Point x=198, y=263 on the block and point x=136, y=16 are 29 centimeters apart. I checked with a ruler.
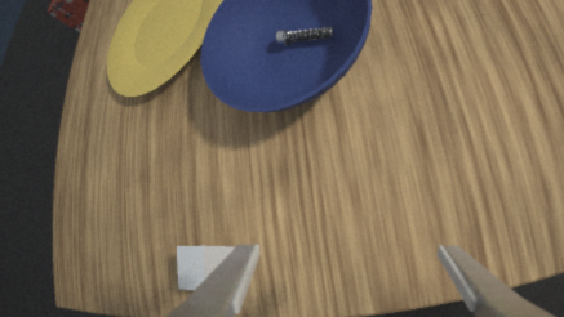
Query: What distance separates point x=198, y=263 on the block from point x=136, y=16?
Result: 29 centimeters
